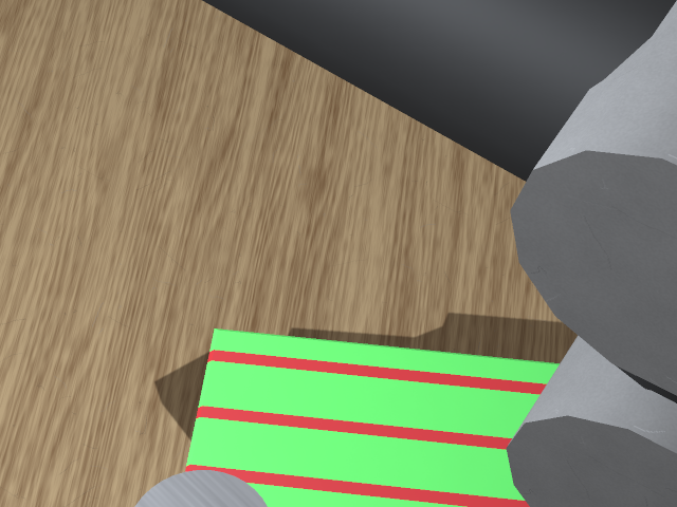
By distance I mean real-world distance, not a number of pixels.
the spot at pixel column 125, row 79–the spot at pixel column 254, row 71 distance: 0.131 meters
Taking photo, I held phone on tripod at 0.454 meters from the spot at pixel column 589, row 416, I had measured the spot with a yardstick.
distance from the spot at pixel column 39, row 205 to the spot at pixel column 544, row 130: 1.251 meters
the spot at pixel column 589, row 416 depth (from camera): 0.454 meters
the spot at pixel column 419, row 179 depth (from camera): 1.631 meters
